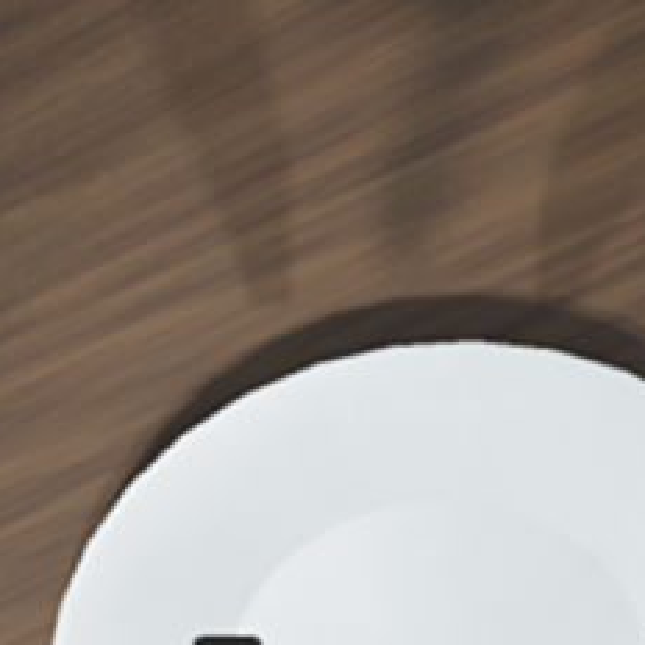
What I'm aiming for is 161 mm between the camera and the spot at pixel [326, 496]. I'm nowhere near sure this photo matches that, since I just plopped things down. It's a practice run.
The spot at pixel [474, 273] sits 195 mm from the camera.
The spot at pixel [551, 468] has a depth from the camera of 194 mm.
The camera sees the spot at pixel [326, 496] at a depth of 197 mm.
